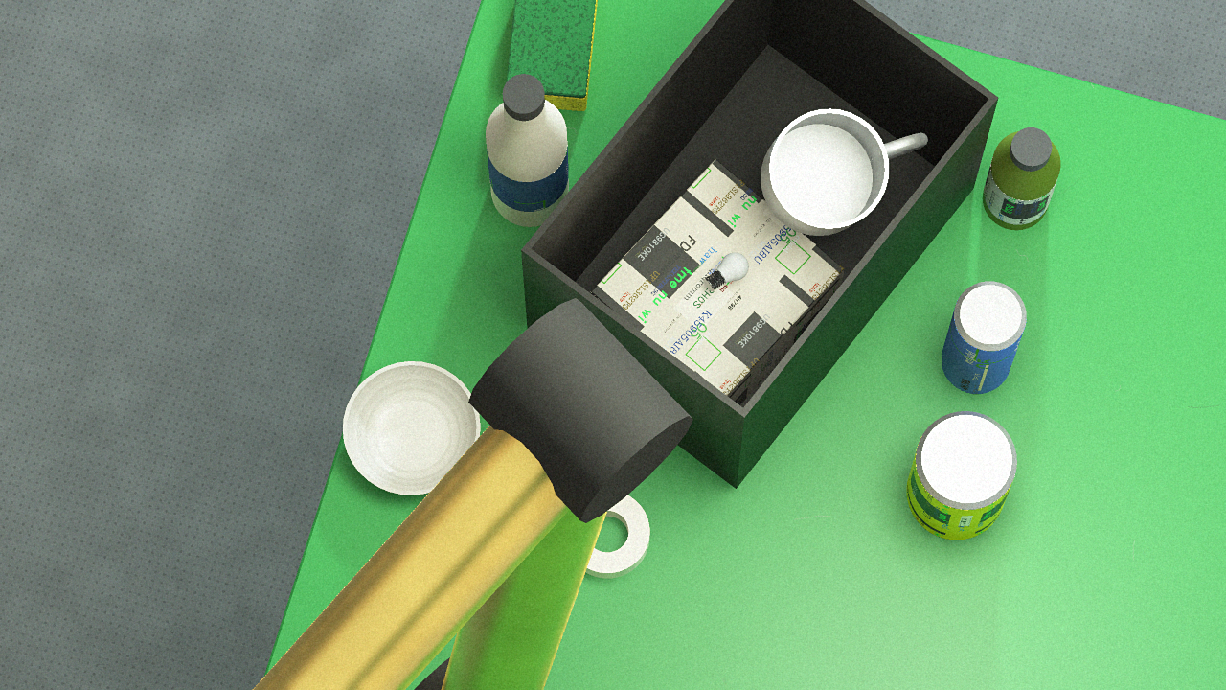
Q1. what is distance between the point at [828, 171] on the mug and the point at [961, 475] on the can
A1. approx. 0.25 m

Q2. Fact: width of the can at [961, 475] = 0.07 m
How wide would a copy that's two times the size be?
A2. 0.14 m

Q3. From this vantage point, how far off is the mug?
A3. approx. 3.04 m

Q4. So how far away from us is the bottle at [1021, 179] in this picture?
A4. approx. 3.04 m

